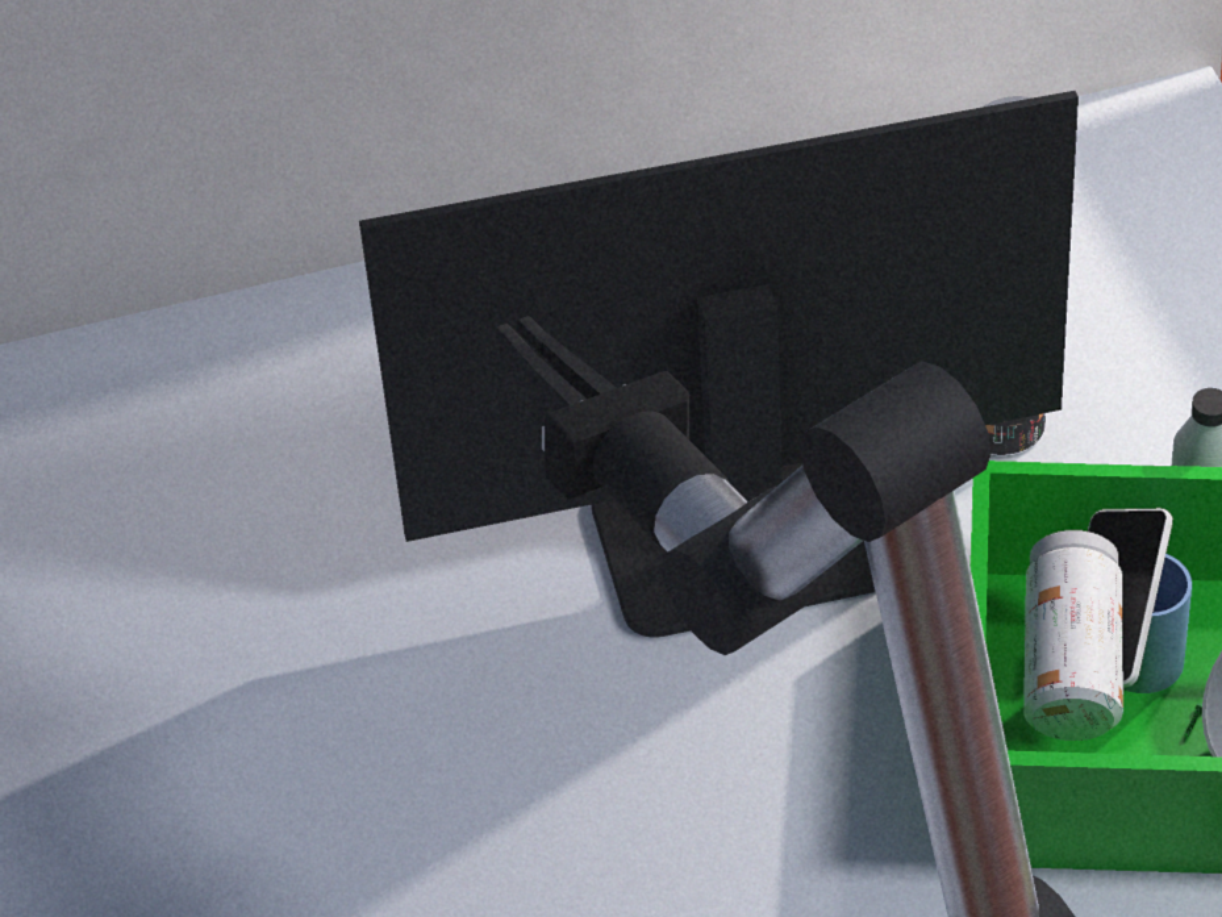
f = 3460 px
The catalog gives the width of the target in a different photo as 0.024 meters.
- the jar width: 0.07 meters
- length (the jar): 0.16 meters
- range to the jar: 2.51 meters
